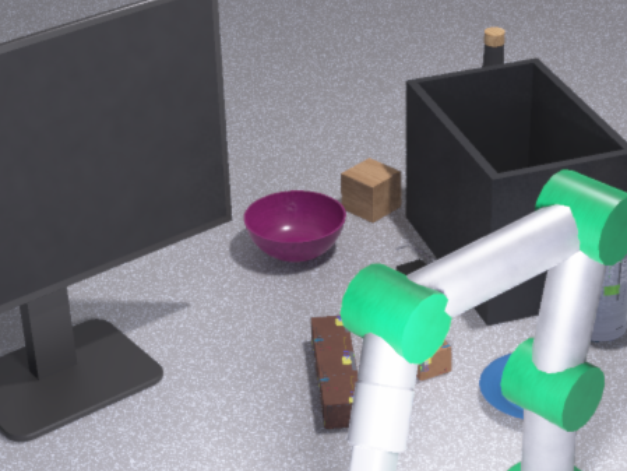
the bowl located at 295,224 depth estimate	2.29 meters
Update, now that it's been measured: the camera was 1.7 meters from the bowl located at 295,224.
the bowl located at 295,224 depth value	1.7 meters
